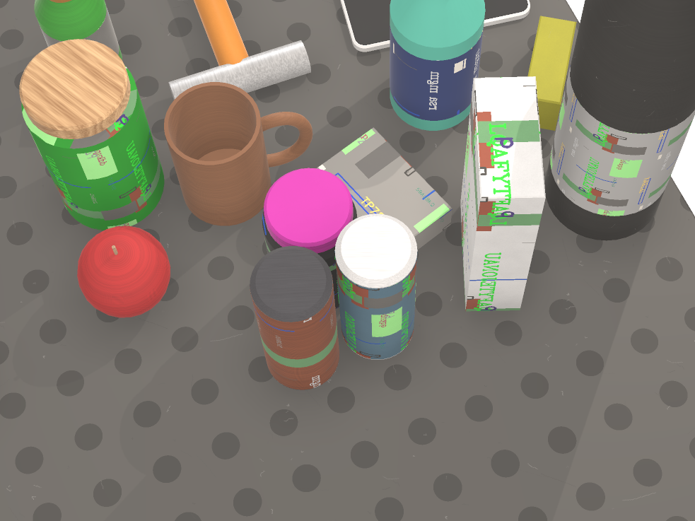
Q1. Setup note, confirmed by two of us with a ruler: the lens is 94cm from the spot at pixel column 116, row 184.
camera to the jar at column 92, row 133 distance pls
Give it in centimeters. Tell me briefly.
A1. Depth: 88cm.

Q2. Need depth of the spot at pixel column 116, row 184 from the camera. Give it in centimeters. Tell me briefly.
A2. It's 94cm away.

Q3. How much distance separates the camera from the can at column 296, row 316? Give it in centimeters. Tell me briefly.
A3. 82.5cm.

